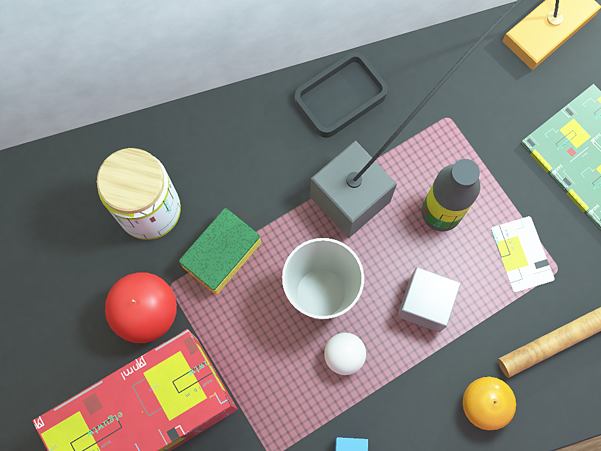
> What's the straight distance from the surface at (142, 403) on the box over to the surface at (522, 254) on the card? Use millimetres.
Measured in 3D, the distance from the surface at (142, 403) on the box to the surface at (522, 254) on the card is 493 mm.
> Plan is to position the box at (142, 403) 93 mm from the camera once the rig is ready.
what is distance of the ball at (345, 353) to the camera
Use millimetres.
The camera sees the ball at (345, 353) at a depth of 965 mm.
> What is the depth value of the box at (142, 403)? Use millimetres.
Measured from the camera, the box at (142, 403) is 903 mm away.
